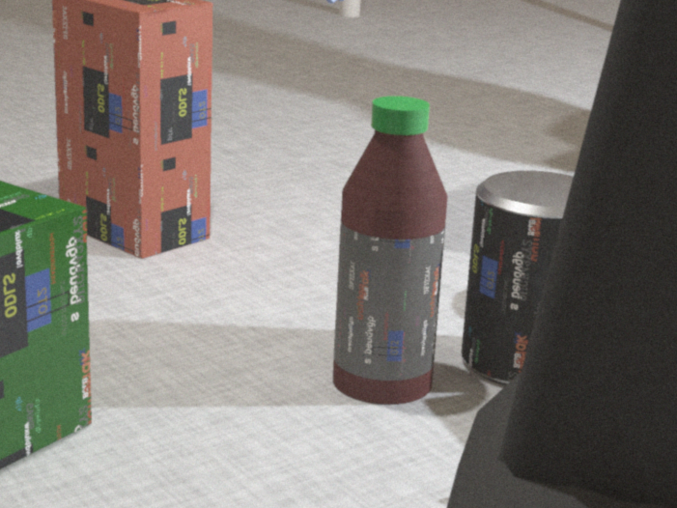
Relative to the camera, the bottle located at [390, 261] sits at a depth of 0.692 m.
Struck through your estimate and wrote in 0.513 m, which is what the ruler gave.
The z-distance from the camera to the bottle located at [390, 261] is 0.513 m.
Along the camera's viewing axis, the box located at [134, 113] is 0.649 m out.
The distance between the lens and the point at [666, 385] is 0.245 m.
